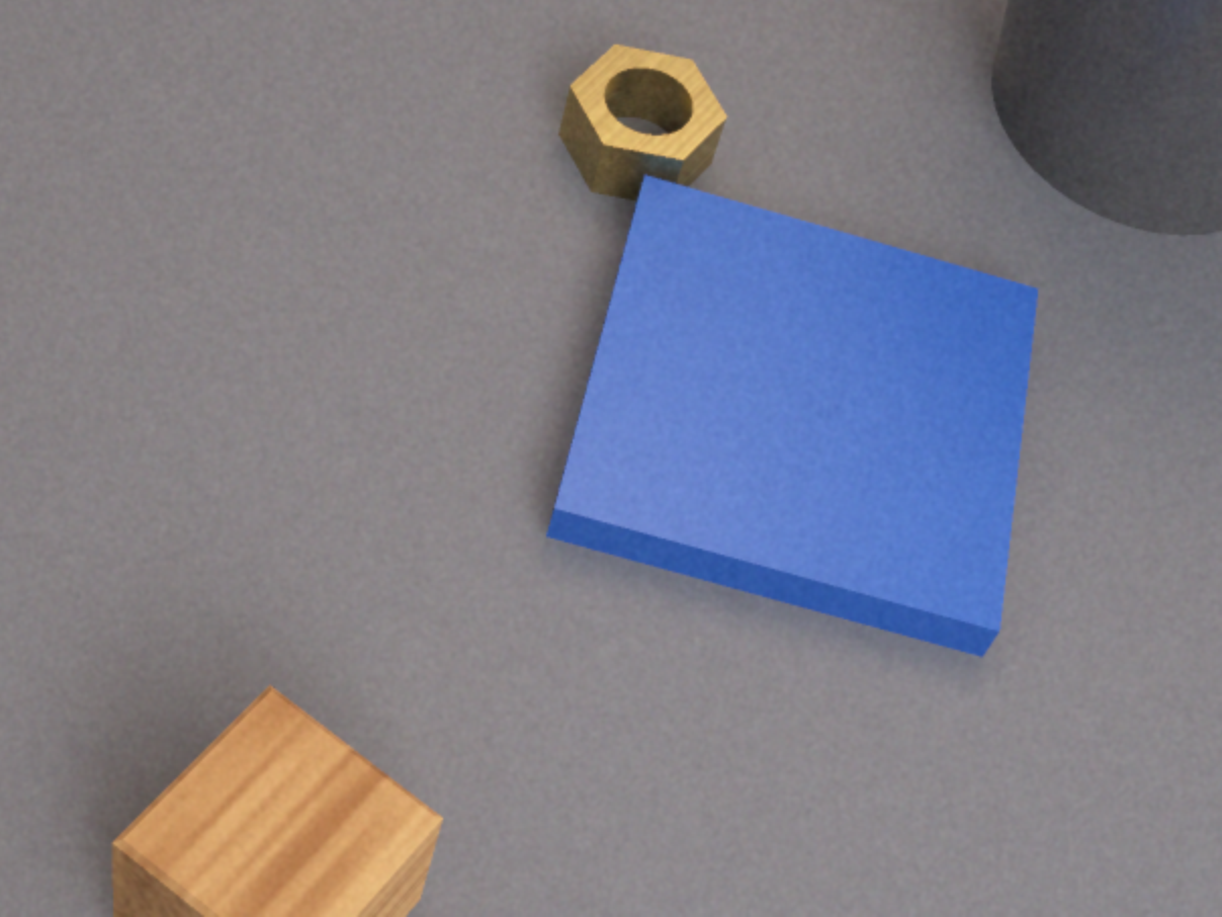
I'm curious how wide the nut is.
2.9 cm
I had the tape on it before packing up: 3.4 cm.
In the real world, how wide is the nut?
3.4 cm
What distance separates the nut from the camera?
48.4 cm
